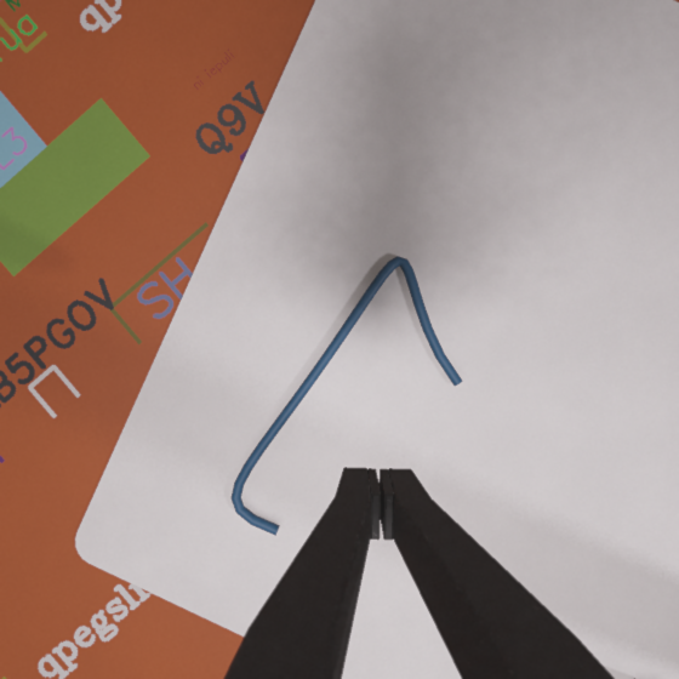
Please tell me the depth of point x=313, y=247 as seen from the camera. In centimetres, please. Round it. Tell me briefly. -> Estimated at 28 cm.
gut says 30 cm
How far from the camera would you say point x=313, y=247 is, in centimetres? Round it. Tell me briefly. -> 28 cm, roughly.
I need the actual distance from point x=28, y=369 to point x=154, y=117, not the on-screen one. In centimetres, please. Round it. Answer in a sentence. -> They're about 19 cm apart.
